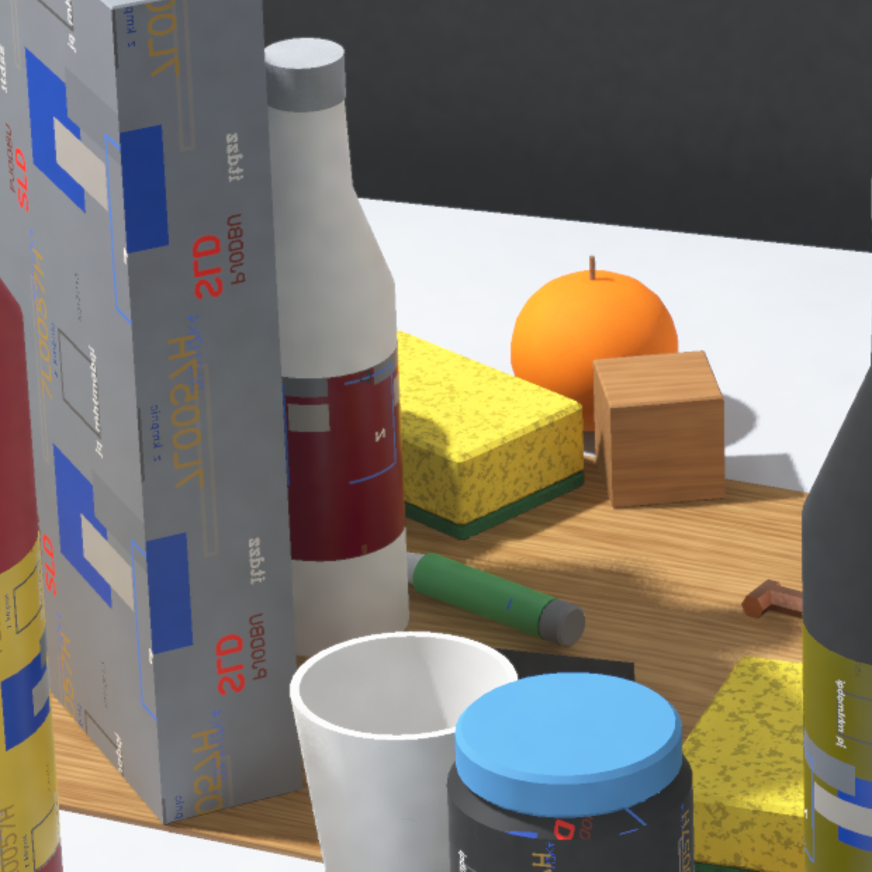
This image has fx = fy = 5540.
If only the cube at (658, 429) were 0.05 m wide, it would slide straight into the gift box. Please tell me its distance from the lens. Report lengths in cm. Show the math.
Real size: about 5.1 cm
Edge pixels: (595, 434), (724, 423)
Apparent size = sqrt((724 - 595)^2 + (434 - 423)^2) = 129 px
Depth = focal length * real size / apparent size = 5540 * 5.1 / 129 = 219.0 cm
